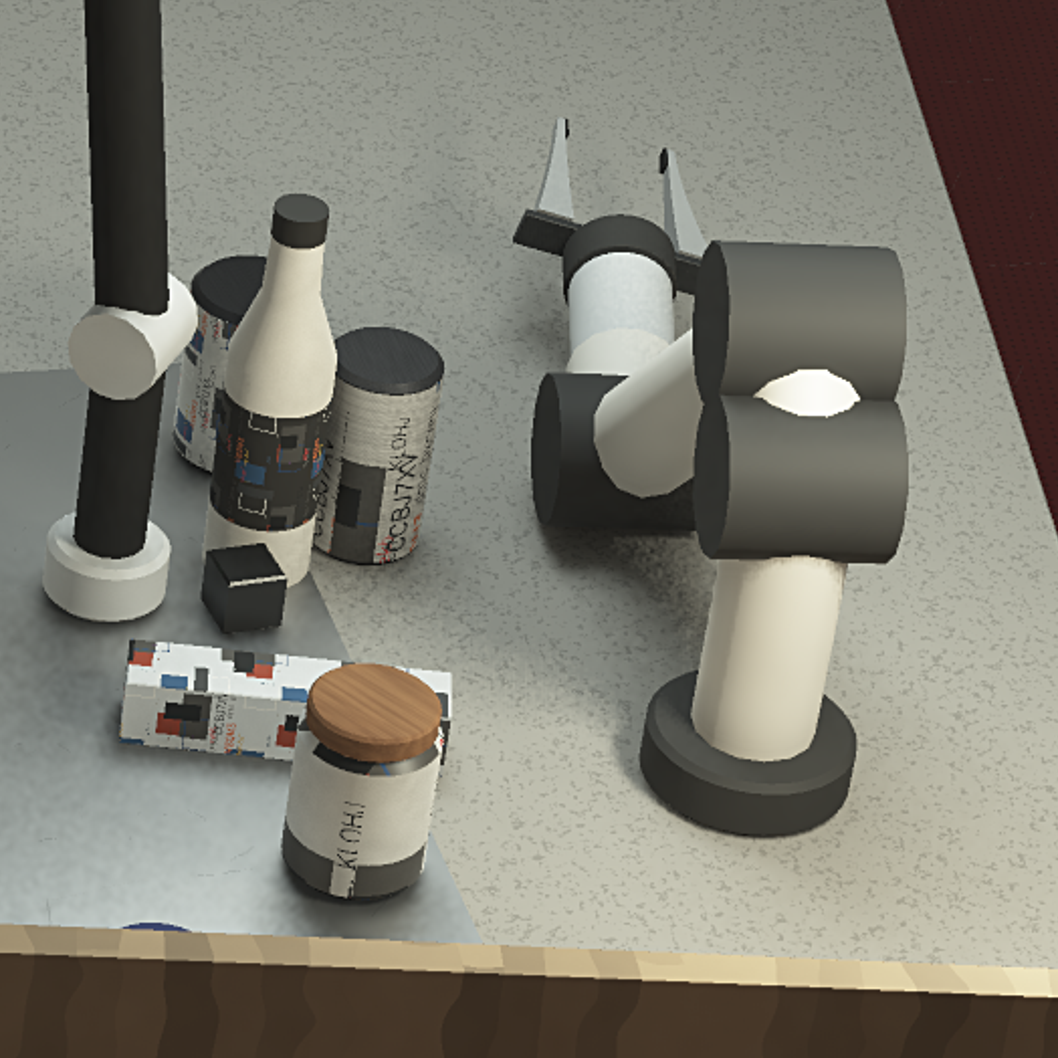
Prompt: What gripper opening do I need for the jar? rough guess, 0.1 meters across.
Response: around 0.07 meters

